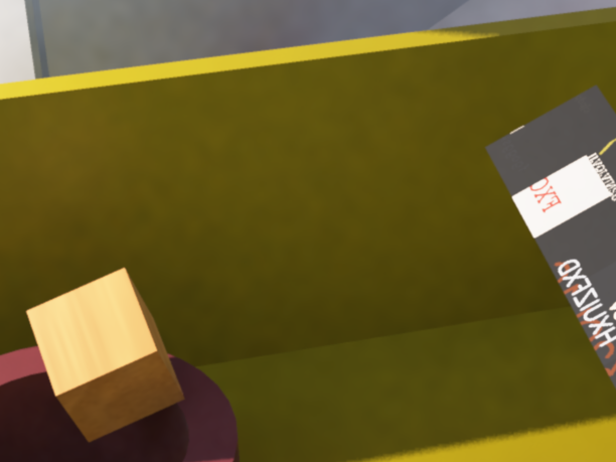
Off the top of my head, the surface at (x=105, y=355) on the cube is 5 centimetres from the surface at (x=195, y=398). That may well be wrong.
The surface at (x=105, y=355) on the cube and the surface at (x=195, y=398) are 4 centimetres apart.
